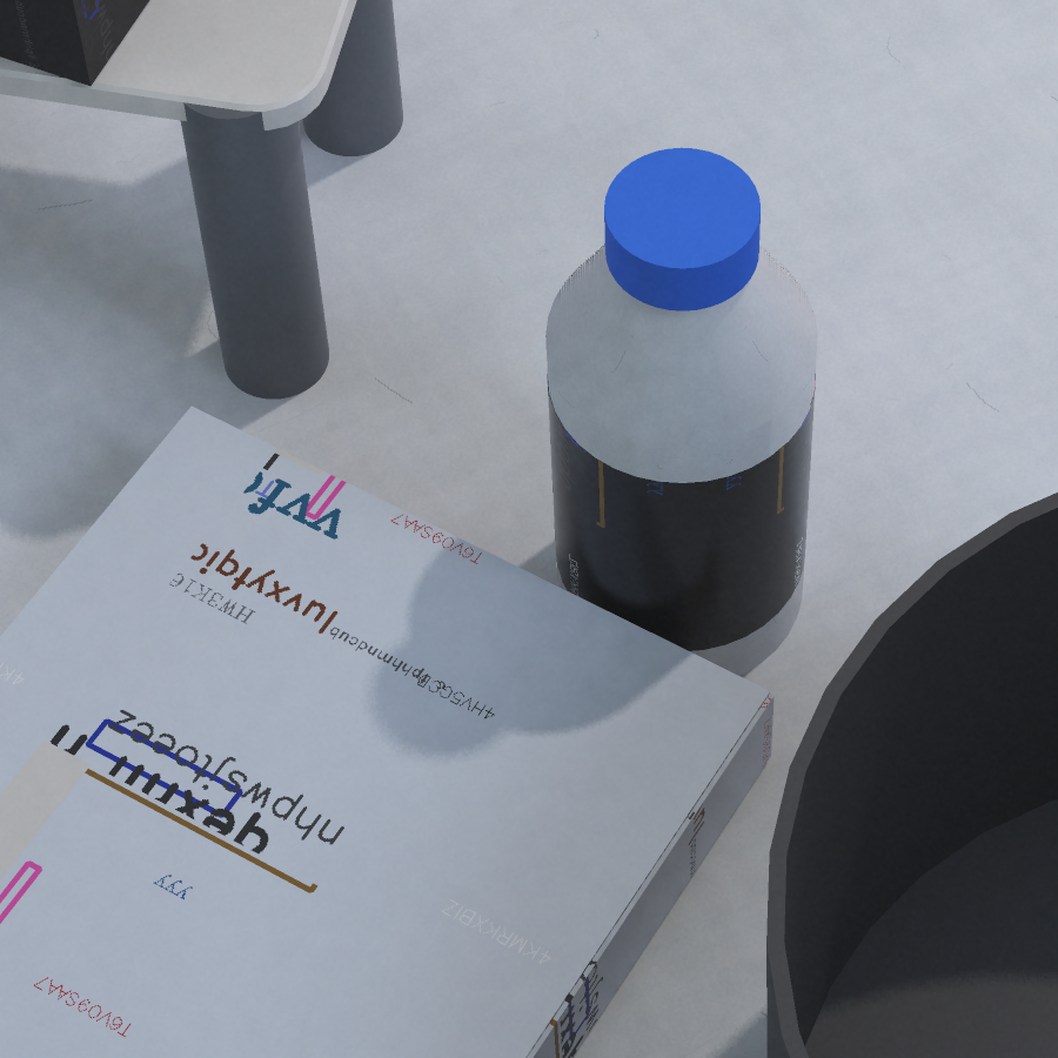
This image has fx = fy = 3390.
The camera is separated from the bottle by 66.4 cm.
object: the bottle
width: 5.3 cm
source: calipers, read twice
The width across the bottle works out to 5.3 cm.
